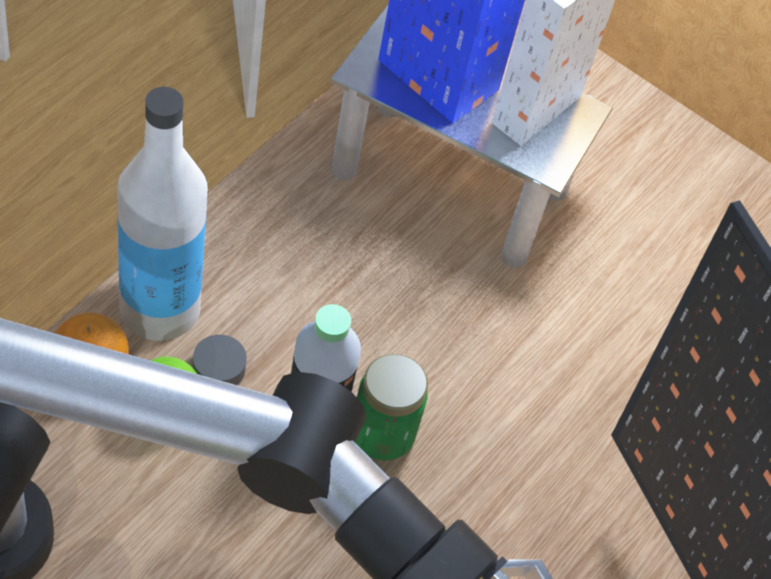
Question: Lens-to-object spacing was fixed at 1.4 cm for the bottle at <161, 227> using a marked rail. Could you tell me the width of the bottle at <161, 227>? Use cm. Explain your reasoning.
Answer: 1.4 cm can't be right, so I'll go by the picture.
Distance from the camera ≈ 136.8 cm
Opposite edges: (117, 213), (206, 213)
Span in the image = 206 - 117 = 89 px
Focal length ≈ 1610 px
Physical span = distance from the camera * span in the image / focal length = 136.8 * 89 / 1610 = 7.6 cm
